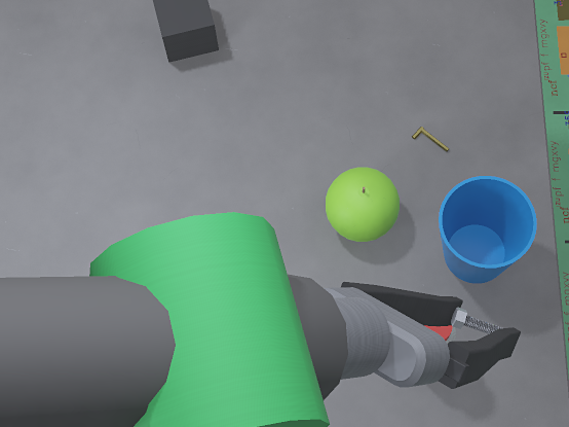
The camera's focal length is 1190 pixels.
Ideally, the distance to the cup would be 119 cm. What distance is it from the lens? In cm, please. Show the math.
True span ≈ 9.2 cm
Opposite edges: (443, 257), (524, 192)
Span in pixels = √((524 - 443)² + (257 - 192)²) = 104 px
Distance from the camera = focal length · true span / span in pixels = 1190 · 9.2 / 104 = 105.3 cm
